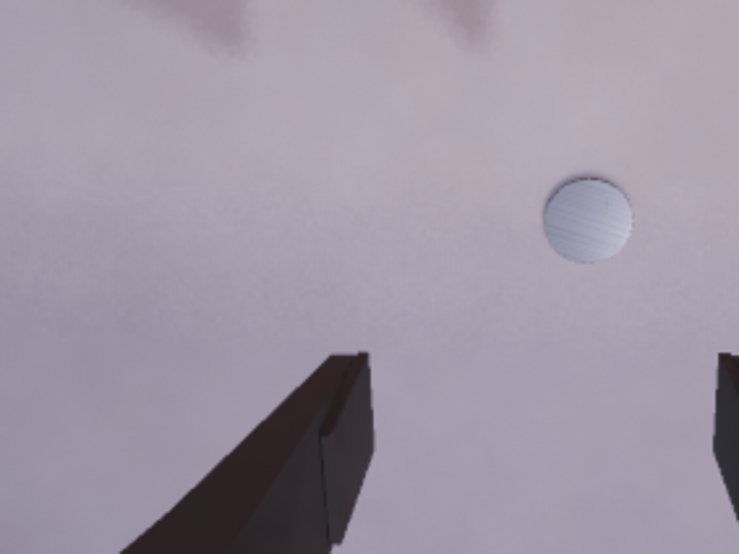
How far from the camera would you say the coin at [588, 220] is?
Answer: ~21.6 centimetres.
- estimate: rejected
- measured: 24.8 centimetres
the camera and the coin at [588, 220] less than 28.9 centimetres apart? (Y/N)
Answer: Y.
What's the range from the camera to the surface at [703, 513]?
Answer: ~28.5 centimetres.
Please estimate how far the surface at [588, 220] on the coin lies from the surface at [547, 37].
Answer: ~6.1 centimetres.
